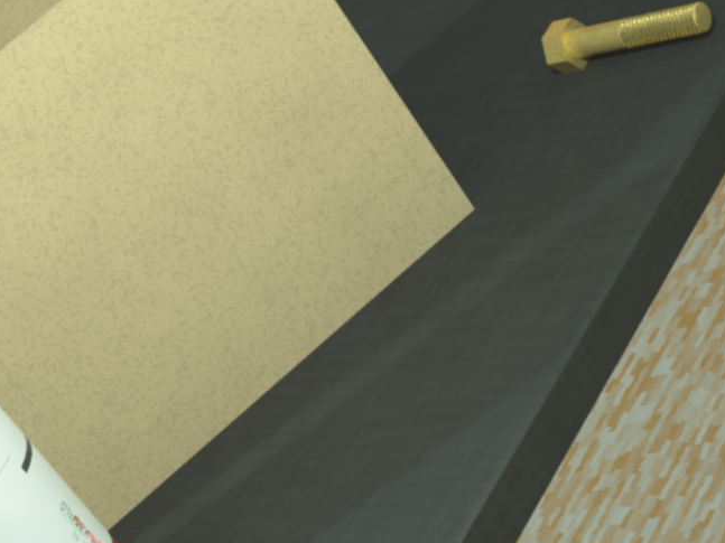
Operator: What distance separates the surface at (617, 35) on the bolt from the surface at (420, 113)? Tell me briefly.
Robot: I get 143 mm.
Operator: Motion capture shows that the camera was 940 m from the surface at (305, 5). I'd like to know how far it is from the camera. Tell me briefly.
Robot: That 940 m doesn't fit this picture. I'd estimate 944 mm.
